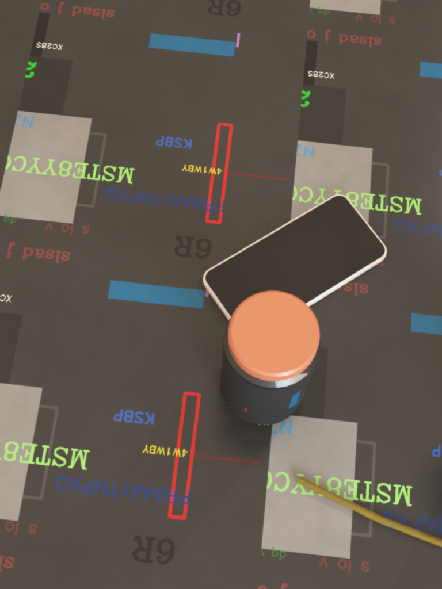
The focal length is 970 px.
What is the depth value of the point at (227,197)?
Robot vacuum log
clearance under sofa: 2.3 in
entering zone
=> 35.8 in
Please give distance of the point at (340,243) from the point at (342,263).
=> 0.8 in
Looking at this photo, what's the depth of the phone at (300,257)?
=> 34.6 in
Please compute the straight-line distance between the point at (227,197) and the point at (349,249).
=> 4.9 in
